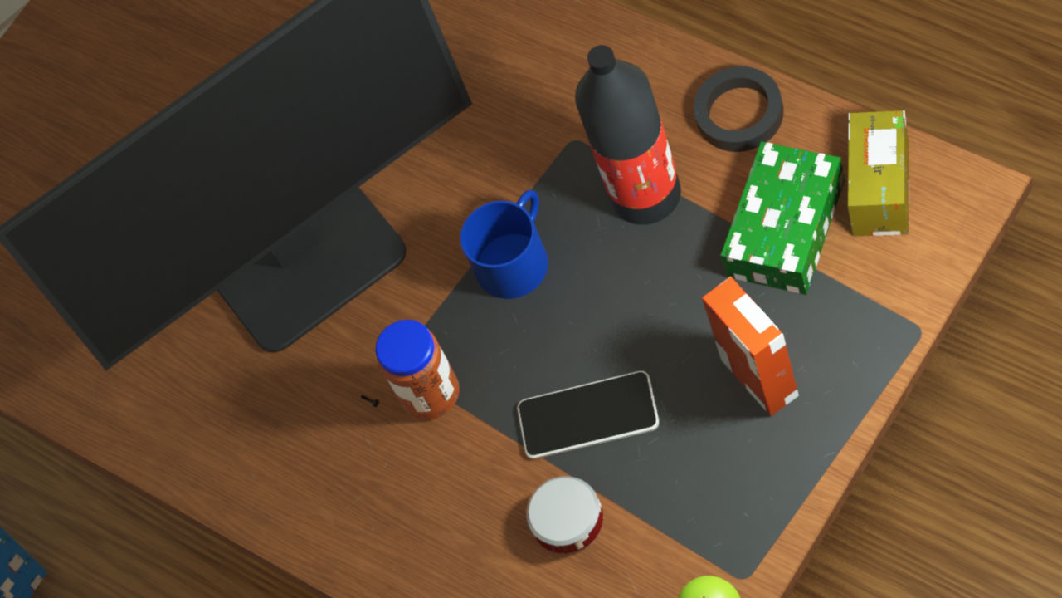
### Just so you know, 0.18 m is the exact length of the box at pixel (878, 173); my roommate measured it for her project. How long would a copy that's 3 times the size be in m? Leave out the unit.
0.54

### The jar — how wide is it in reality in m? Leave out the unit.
0.09

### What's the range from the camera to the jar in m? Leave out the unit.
3.51

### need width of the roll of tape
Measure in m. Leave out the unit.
0.13

